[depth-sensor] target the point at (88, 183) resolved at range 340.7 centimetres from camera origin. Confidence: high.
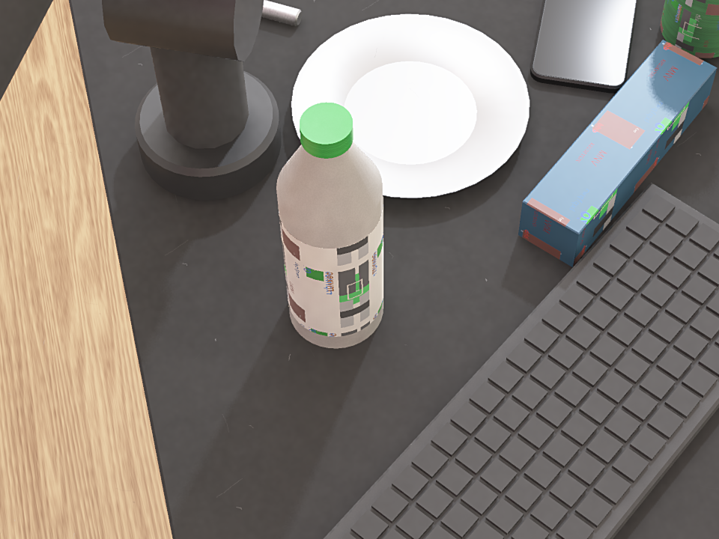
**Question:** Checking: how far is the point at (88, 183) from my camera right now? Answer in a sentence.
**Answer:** I'll go with the given 340.7 centimetres.

